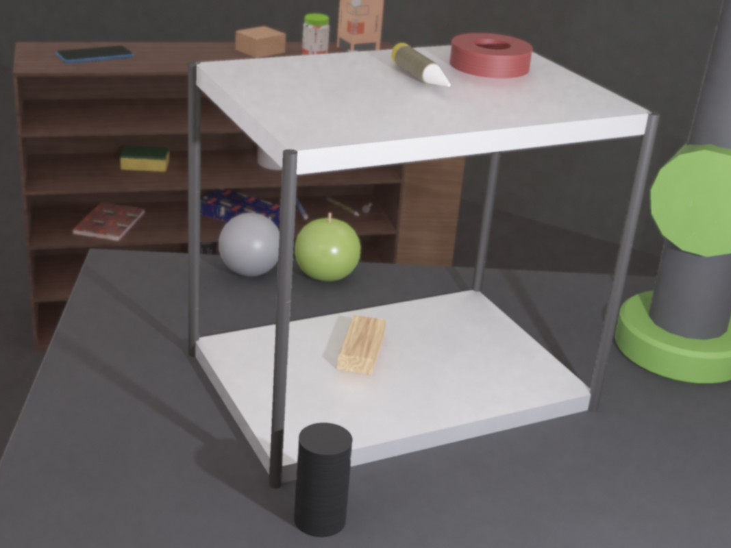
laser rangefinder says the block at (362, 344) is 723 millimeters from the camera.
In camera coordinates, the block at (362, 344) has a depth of 723 millimeters.
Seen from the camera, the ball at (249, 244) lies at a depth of 818 millimeters.
